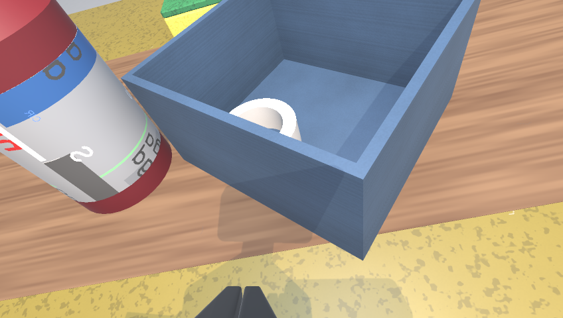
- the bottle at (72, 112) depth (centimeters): 13.4
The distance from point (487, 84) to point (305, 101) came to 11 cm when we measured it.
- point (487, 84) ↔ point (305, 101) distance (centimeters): 11
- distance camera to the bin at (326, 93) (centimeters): 19.9
